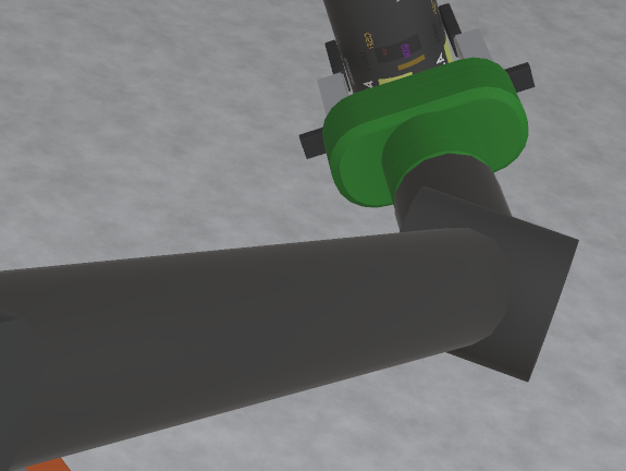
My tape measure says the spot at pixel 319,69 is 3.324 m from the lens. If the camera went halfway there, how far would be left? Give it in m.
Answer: 1.662 m
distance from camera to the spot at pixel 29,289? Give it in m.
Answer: roughly 0.439 m
